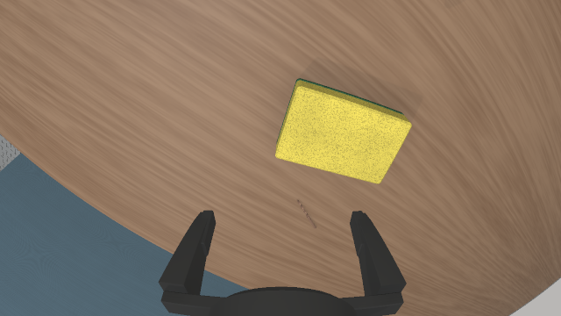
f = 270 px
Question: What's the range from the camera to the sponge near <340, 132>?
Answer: 24.1 cm.

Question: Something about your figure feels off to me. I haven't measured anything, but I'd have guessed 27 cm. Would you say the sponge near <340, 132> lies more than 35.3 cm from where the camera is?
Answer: Nope.

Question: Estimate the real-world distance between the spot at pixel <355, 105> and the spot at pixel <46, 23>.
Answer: 34.9 cm.

